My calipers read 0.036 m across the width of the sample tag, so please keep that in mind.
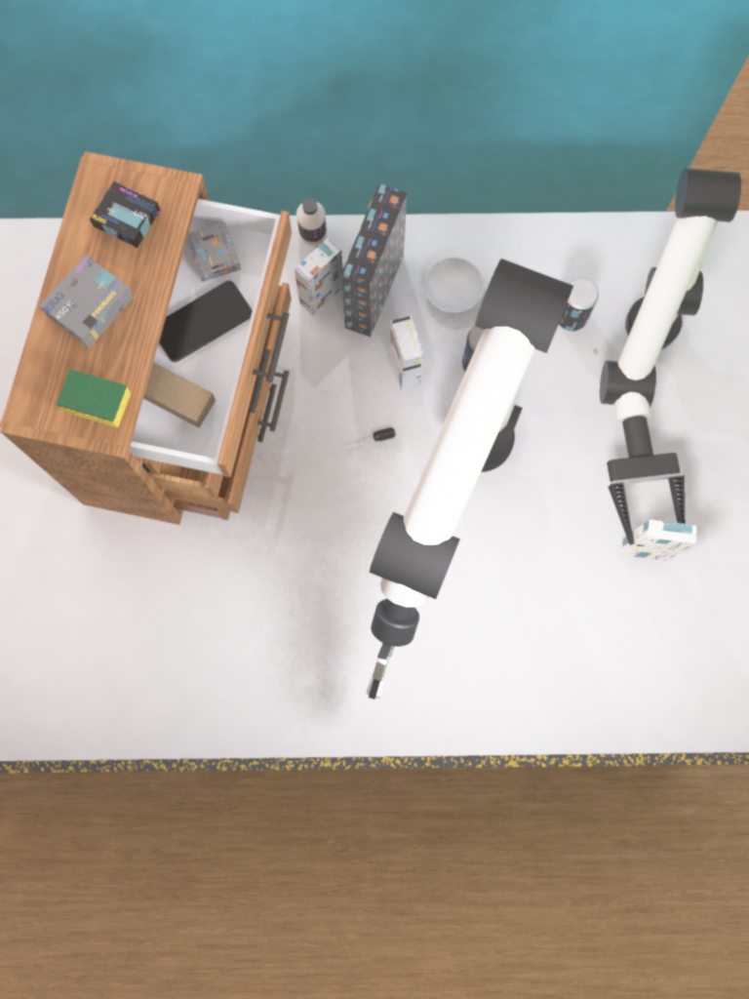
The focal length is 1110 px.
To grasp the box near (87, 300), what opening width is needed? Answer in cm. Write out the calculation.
Depth ≈ 170.1 cm
Edge pixels: (62, 328), (110, 274)
Size in pixels = √((110 − 62)² + (328 − 274)²) = 72 px
Actual size = depth × size in pixels ÷ focal length = 170.1 × 72 ÷ 1110 = 11.0 cm
